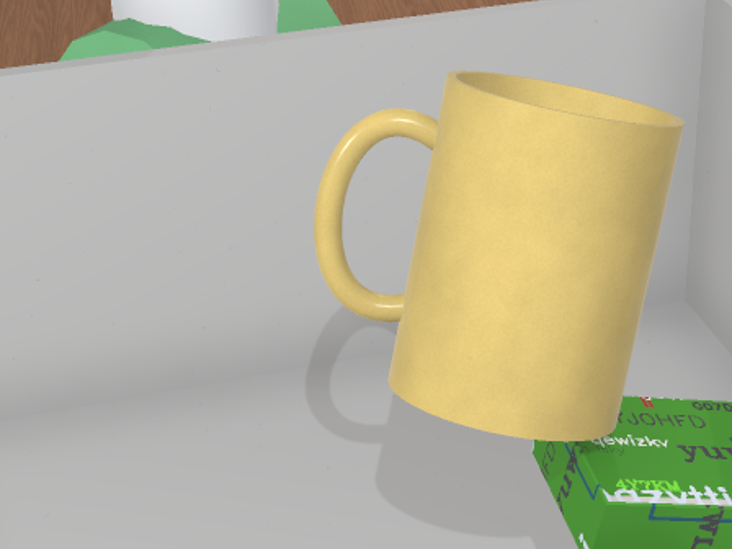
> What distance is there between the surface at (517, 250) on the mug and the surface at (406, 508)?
212 mm
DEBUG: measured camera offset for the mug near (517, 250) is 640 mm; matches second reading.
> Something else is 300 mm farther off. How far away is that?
940 mm
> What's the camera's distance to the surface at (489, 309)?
646 mm
